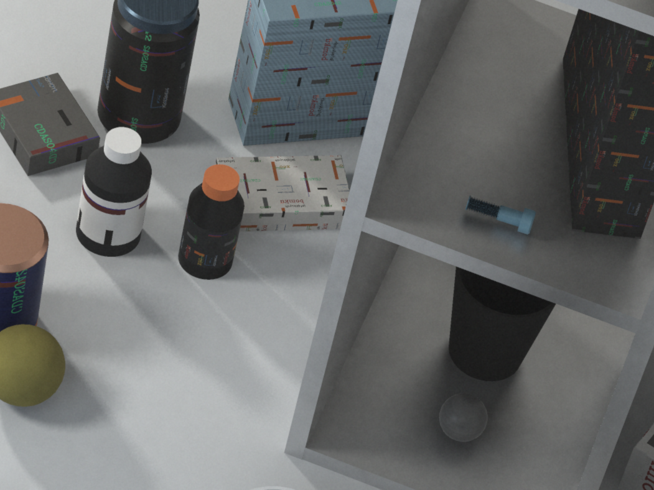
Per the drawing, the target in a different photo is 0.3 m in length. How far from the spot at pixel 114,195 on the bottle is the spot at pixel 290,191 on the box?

0.18 m

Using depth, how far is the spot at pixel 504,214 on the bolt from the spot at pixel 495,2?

0.24 m

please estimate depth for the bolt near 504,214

2.24 m

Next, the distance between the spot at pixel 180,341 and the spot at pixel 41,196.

0.19 m

